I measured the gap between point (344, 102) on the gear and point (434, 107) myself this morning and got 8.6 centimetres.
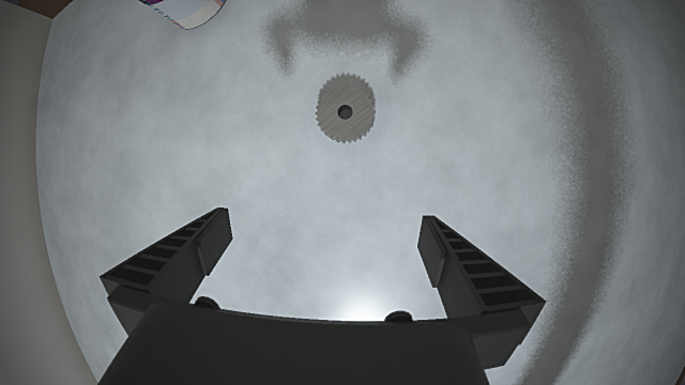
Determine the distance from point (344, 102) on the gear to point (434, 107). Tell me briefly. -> A straight line from point (344, 102) on the gear to point (434, 107) would be 8.6 centimetres long.
